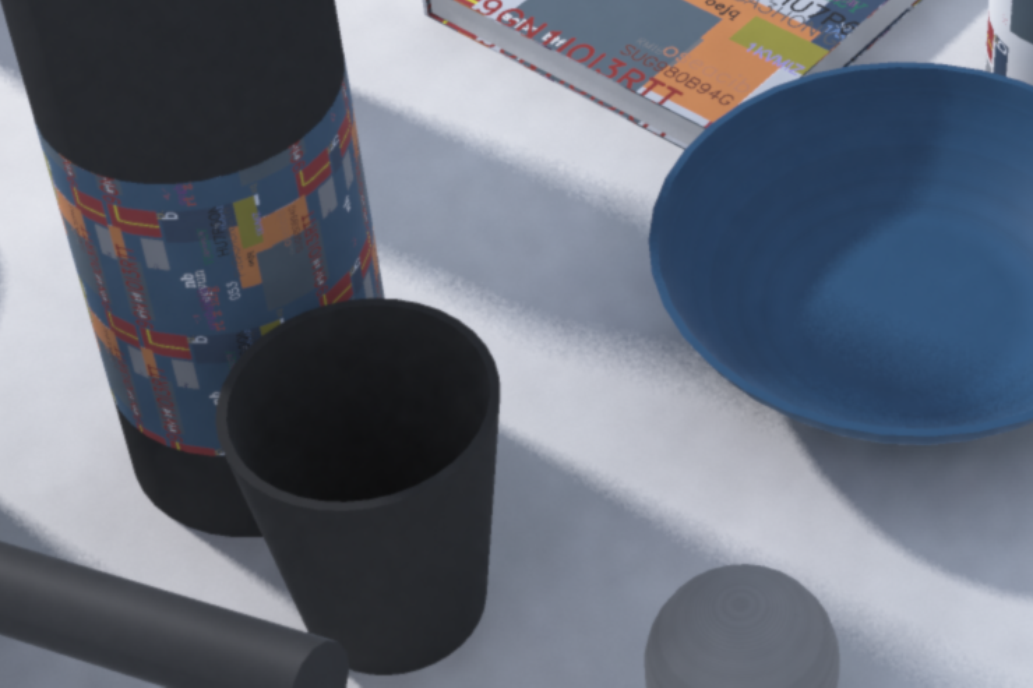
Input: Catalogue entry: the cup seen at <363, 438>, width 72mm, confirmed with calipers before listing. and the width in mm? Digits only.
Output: 72
